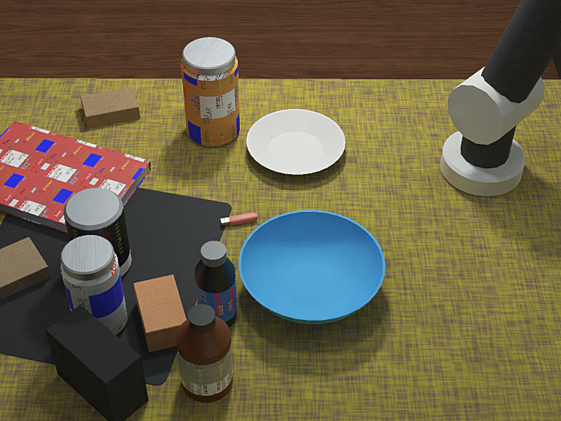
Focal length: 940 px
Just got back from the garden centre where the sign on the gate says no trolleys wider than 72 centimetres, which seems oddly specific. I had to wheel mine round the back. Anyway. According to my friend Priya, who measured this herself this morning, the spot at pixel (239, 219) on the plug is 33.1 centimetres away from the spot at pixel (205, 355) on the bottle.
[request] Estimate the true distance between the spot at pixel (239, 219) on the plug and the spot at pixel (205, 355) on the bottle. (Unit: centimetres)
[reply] 33.1 cm.
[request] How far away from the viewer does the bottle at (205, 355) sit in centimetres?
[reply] ~114.6 cm.
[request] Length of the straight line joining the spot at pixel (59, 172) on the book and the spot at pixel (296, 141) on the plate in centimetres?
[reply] ~39.1 cm.
